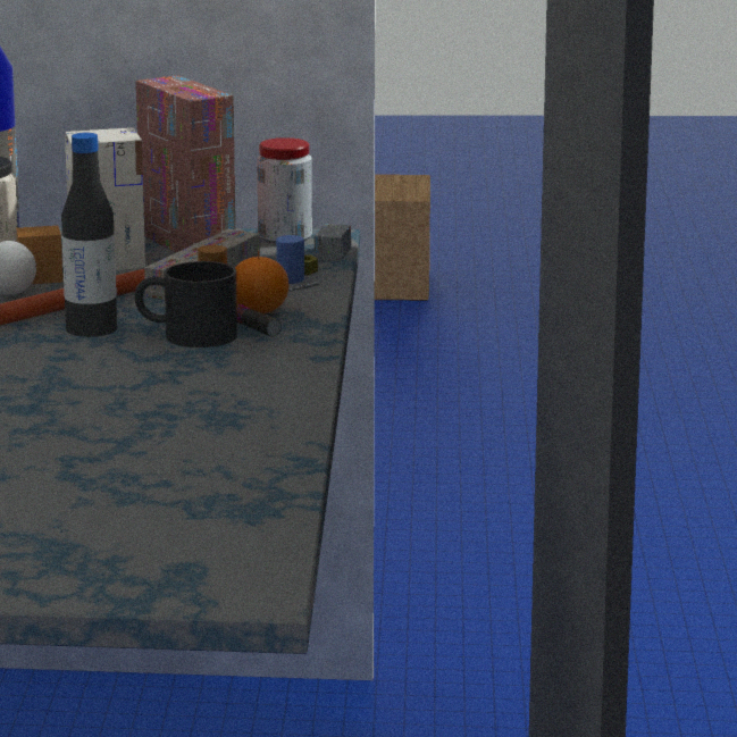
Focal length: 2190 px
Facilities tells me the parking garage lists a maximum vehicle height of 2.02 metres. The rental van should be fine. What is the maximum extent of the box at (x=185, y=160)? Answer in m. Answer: 0.22 metres
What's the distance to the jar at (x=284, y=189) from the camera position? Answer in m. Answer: 2.84 metres
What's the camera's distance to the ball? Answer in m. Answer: 2.64 metres
